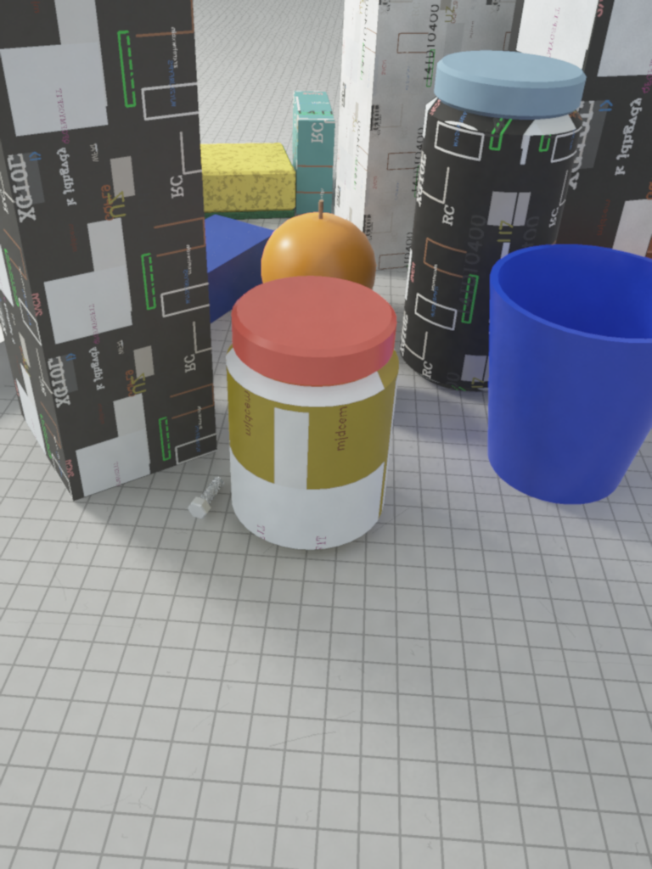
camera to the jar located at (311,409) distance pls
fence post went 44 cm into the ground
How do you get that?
True size ~ 6.1 cm
Opposite edges: (228, 412), (393, 412)
Size in pixels = 393 - 228 = 165 px
Focal length ~ 790 px
Depth = focal length * true size / size in pixels = 790 * 6.1 / 165 = 29.2 cm
